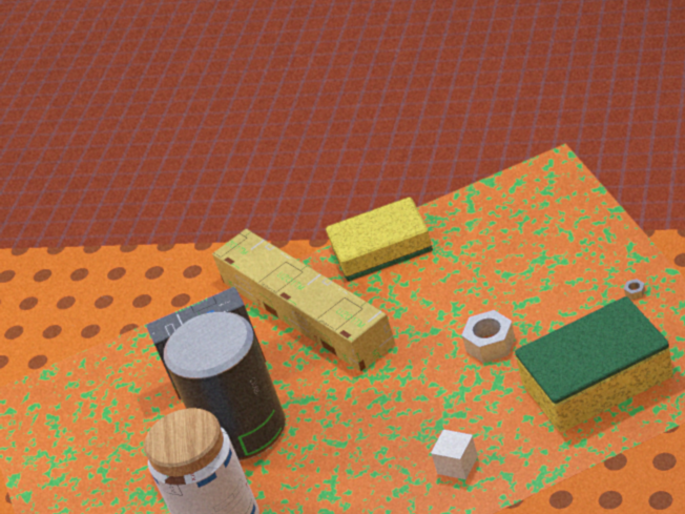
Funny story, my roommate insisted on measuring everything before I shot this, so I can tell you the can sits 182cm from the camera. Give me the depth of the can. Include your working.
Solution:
Distance from the camera = 182.0 cm (your figure)
There's nothing to calculate: the depth is 182.0 cm.
